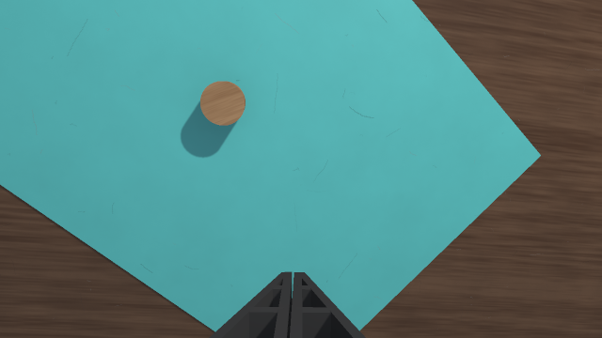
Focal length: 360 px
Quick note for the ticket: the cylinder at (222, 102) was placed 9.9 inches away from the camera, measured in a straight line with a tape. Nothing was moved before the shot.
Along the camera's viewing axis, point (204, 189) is 11.2 inches out.
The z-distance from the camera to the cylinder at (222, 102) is 9.9 inches.
